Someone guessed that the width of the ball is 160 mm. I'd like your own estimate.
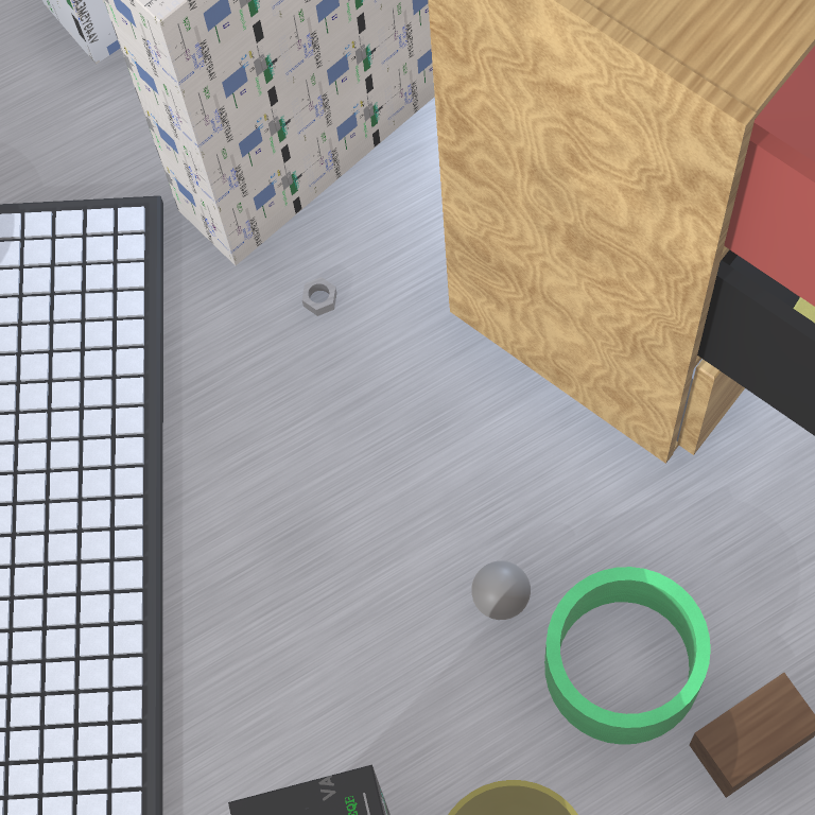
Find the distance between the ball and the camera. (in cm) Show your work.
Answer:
Real size ≈ 3.3 cm
Edge pixels: (471, 590), (530, 590)
Size in pixels = 530 − 471 = 59 px
Focal length ≈ 1930 px
Depth = focal length × real size / size in pixels = 1930 × 3.3 / 59 = 107.9 cm
